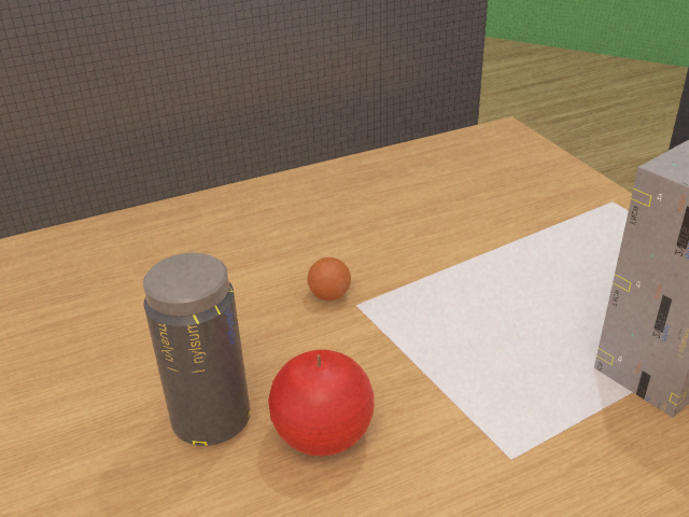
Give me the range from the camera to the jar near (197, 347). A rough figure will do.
54 cm
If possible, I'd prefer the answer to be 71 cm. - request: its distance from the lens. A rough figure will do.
54 cm
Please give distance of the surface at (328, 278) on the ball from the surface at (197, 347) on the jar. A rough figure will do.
21 cm
